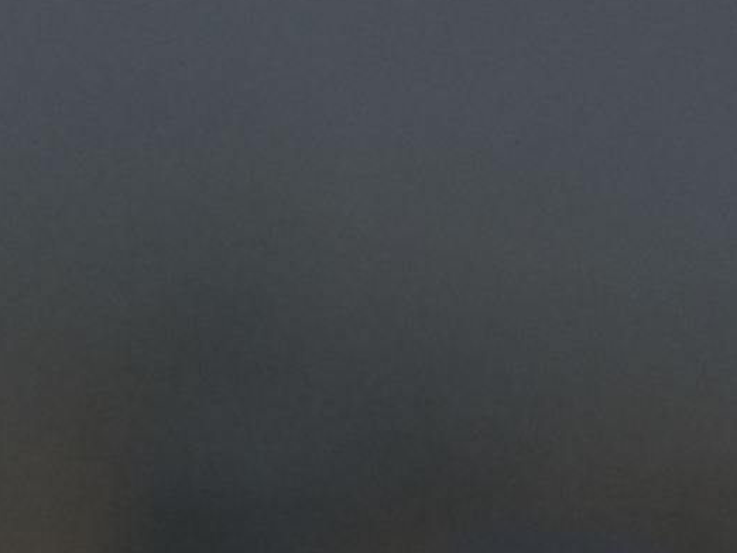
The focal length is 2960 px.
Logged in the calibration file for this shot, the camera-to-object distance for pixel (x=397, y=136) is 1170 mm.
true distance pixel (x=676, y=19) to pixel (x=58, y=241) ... 262 mm
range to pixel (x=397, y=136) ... 1170 mm
